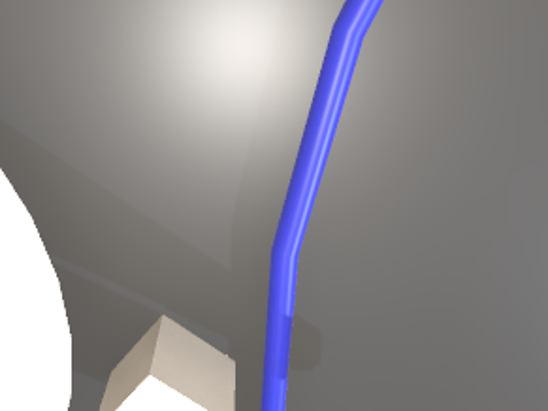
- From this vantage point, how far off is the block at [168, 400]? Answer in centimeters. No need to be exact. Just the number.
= 12
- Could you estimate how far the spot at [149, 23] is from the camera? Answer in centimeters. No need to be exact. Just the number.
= 12
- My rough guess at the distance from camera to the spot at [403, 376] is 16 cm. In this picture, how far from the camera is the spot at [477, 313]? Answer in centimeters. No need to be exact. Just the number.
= 15
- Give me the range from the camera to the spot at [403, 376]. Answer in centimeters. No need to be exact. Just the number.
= 15
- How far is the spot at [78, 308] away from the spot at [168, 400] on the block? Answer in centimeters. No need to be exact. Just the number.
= 3
